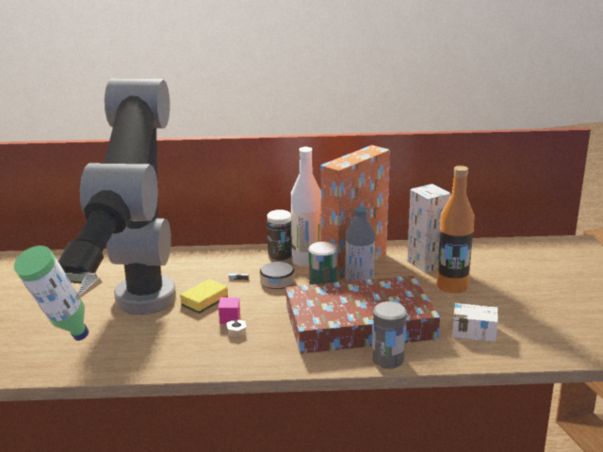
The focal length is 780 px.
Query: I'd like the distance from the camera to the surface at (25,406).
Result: About 2.48 m.
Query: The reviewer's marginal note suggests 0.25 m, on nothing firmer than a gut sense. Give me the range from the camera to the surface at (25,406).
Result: About 2.48 m.
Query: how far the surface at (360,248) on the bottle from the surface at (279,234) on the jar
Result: About 0.25 m.
